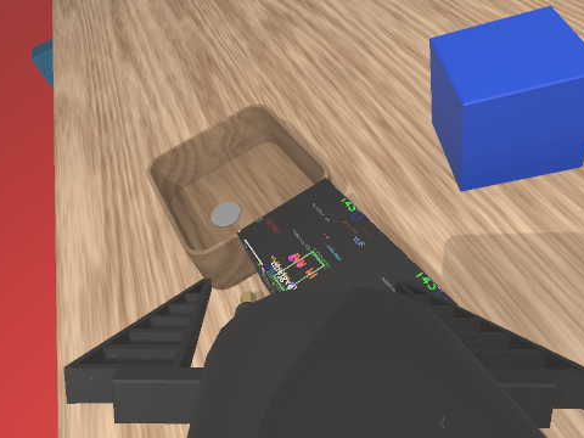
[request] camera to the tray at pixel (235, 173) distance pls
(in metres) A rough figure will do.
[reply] About 0.32 metres
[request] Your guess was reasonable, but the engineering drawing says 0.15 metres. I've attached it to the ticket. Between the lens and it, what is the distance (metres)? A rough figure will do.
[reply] 0.15 metres
